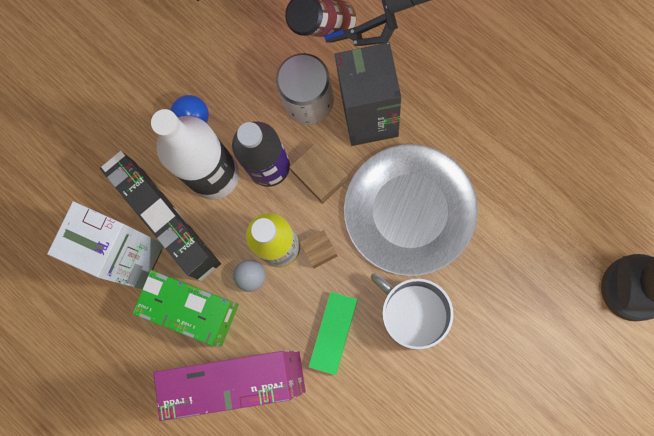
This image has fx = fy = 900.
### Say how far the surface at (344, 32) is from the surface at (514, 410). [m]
0.568 meters.

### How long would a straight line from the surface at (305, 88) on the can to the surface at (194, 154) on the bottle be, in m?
0.199 meters.

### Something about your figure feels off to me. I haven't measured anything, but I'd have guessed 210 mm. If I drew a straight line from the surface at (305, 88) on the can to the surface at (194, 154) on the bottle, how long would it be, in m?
0.199 meters.

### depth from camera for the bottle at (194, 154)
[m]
1.106 meters.

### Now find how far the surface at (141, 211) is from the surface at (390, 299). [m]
0.365 meters.

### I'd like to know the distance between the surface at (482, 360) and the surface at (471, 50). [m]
0.45 meters.

